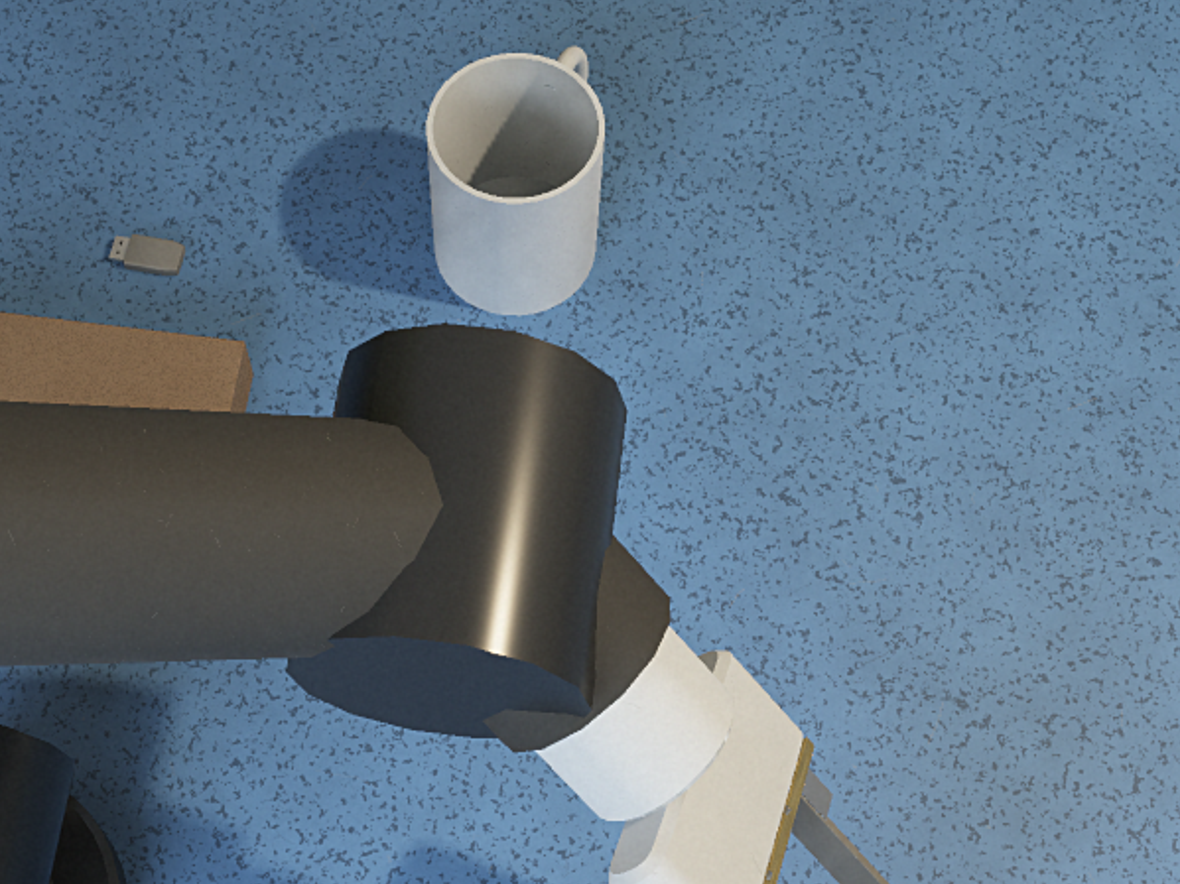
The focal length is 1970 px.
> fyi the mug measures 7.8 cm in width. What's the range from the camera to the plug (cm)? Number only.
99.5
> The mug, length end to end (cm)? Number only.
12.6
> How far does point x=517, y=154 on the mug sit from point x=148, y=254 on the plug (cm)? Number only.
19.2
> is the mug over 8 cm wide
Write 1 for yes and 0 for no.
0
